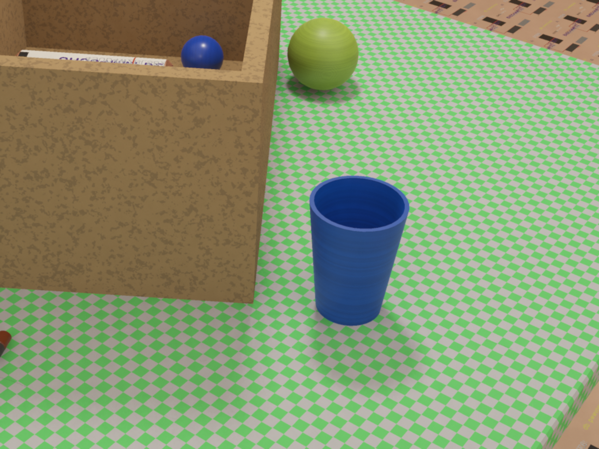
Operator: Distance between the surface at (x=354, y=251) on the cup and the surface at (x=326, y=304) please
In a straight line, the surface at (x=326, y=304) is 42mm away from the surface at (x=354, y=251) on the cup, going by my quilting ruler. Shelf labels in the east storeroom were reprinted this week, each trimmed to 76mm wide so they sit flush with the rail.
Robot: 42mm.
